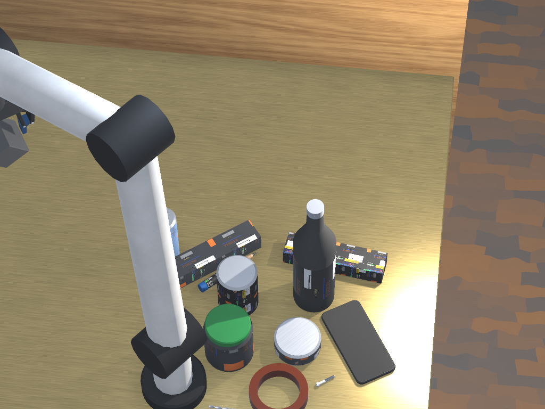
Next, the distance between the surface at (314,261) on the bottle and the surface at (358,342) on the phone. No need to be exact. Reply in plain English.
approx 0.2 metres
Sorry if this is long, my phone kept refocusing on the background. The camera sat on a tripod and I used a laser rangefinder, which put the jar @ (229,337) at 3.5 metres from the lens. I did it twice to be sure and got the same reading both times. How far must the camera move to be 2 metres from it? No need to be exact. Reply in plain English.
It works out to 1.5 metres.
